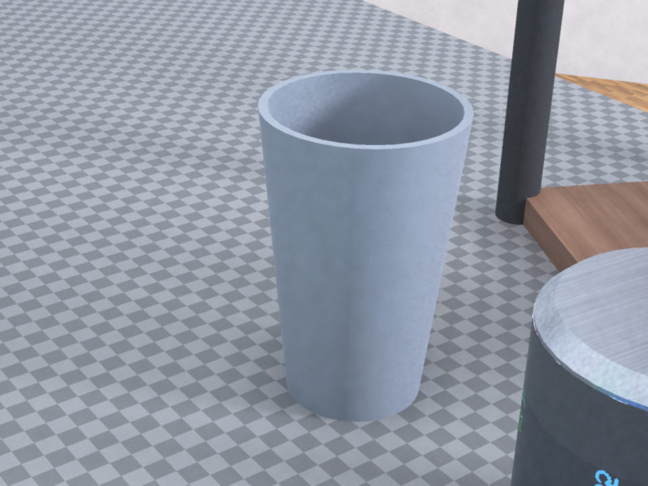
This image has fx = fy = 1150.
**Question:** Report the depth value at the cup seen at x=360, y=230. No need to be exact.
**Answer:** about 36cm

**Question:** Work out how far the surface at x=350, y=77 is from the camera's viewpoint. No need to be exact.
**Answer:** about 41cm

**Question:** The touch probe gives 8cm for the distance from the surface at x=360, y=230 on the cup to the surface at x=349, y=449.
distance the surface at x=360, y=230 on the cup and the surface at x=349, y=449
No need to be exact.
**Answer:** 8cm

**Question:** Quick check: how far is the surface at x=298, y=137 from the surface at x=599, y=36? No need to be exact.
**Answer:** about 279cm

